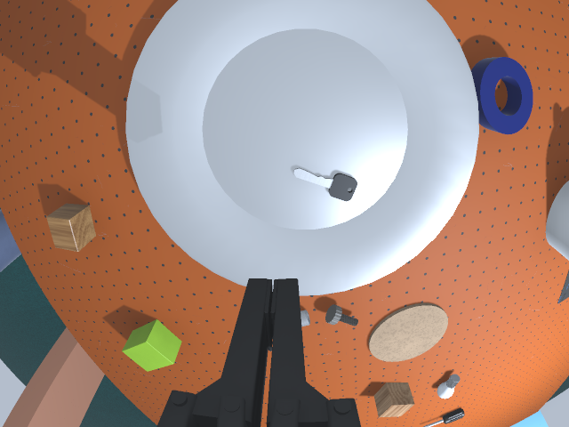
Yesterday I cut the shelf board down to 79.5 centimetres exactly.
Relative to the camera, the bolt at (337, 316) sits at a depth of 24.7 centimetres.
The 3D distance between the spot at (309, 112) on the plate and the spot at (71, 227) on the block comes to 21.9 centimetres.
